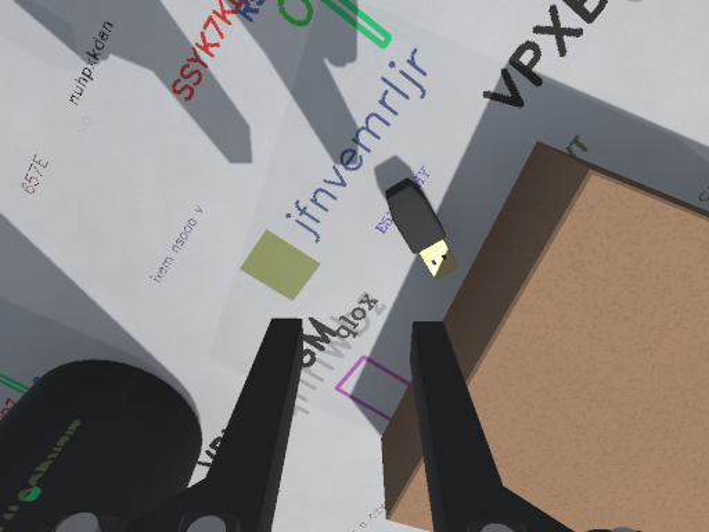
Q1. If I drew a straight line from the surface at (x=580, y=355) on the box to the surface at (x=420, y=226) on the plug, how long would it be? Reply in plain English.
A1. Straight-line distance, the surface at (x=580, y=355) on the box to the surface at (x=420, y=226) on the plug: 5.6 centimeters.

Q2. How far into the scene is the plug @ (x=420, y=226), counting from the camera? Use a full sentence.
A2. The camera sees the plug @ (x=420, y=226) at a depth of 14.3 centimeters.

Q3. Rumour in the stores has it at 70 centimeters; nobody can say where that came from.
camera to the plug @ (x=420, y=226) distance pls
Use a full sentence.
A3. The distance from the camera to the plug @ (x=420, y=226) is 14.3 centimeters.

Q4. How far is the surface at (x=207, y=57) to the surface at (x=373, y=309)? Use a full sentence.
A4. The segment joining the surface at (x=207, y=57) and the surface at (x=373, y=309) has a length of 9.3 centimeters.

